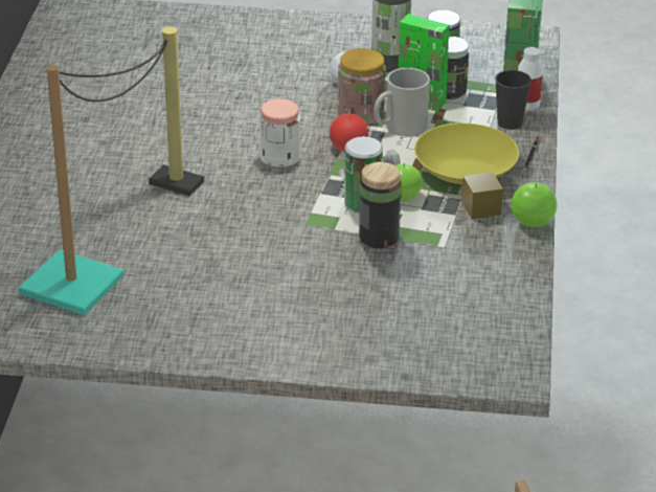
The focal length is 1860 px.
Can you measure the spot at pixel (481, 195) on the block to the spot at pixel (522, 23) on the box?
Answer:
Taking depth into account, the spot at pixel (481, 195) on the block and the spot at pixel (522, 23) on the box are 0.46 metres apart.
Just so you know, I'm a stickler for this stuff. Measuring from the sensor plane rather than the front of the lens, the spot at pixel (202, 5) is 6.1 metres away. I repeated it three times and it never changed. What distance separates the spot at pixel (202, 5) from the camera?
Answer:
The range from the camera to the spot at pixel (202, 5) is 6.1 metres.
